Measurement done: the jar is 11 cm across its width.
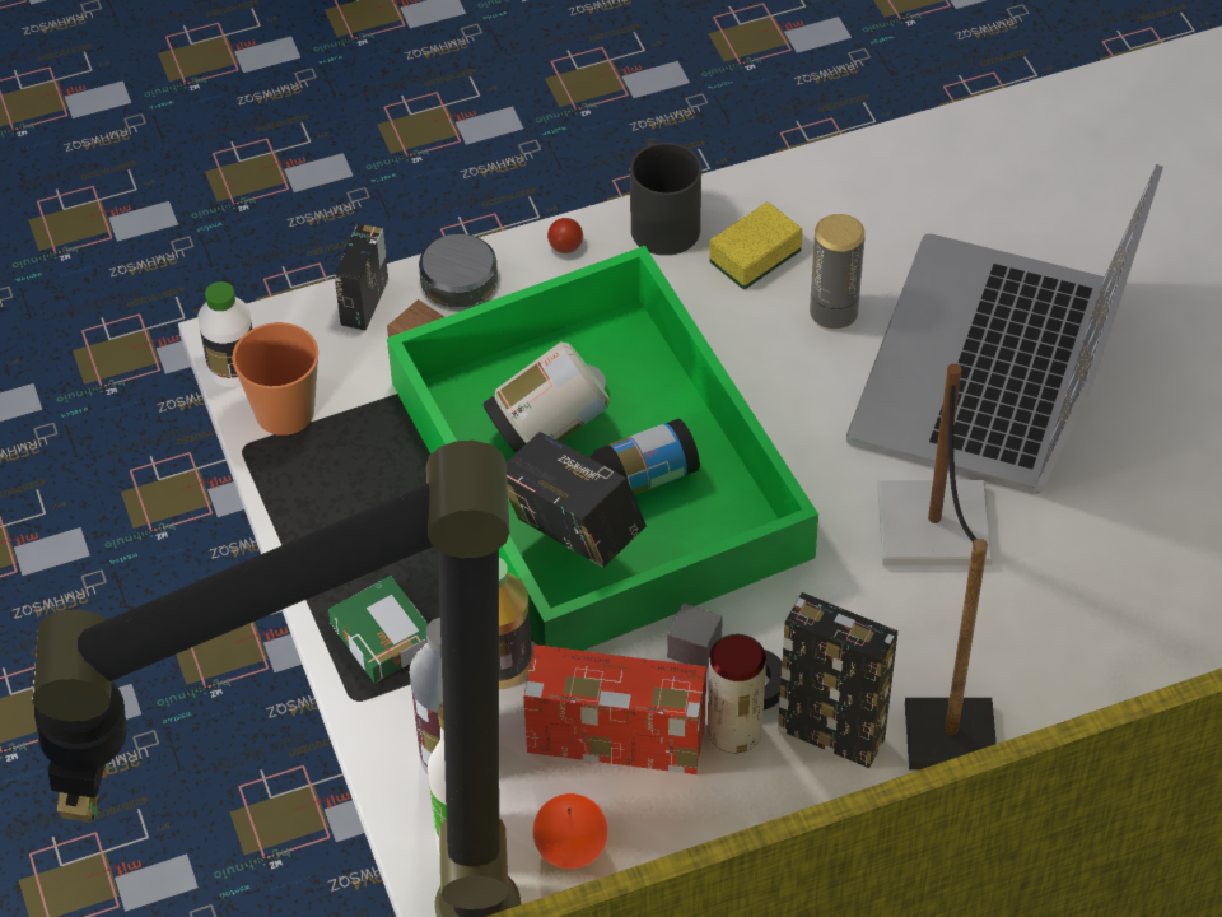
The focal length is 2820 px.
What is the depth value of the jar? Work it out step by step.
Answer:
Real size ≈ 11.0 cm (from the question)
Opposite edges: (501, 435), (590, 370)
Apparent size = √((590 − 501)² + (435 − 370)²) = 110 px
Depth = focal length × real size / apparent size = 2820 × 11.0 / 110 = 282.0 cm
